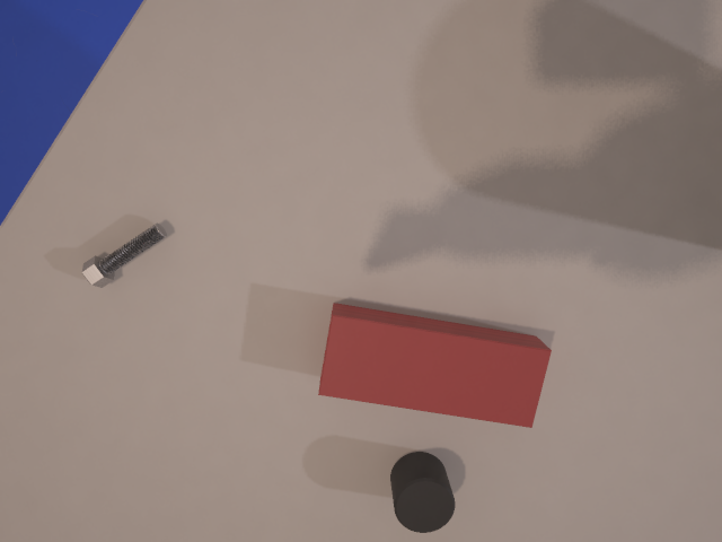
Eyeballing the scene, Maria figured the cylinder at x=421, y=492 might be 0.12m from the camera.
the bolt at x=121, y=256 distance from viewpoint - 0.26m
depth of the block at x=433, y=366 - 0.26m
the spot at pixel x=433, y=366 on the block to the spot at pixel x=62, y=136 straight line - 0.2m
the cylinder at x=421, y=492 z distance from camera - 0.27m
